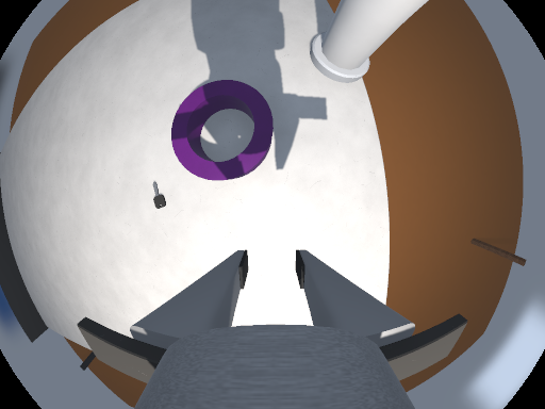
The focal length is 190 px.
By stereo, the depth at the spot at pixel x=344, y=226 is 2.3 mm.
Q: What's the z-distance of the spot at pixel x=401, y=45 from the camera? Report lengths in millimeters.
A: Around 945 mm
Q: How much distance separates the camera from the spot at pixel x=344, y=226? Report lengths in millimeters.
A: It looks closer to 258 mm, so I'd double-check that 2.3 mm.
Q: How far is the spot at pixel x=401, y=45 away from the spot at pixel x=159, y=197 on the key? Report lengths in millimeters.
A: Around 1952 mm
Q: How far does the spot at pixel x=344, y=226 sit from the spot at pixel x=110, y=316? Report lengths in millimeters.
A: Around 540 mm
